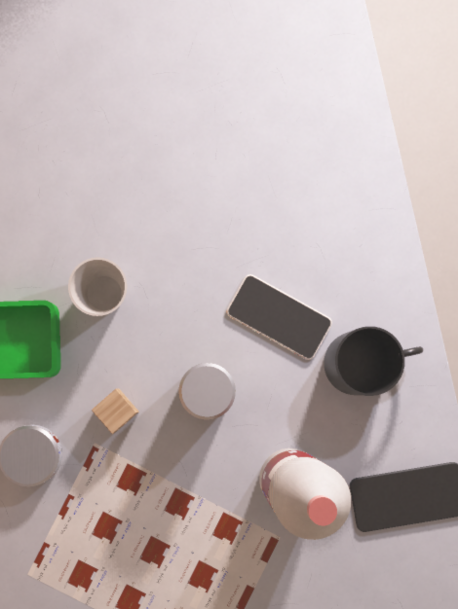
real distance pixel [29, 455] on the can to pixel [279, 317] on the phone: 40 cm.
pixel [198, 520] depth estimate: 115.1 cm.
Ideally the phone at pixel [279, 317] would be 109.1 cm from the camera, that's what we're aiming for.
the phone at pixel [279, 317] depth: 117.7 cm.
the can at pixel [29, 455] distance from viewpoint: 111.8 cm.
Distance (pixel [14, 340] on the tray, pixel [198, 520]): 36.9 cm.
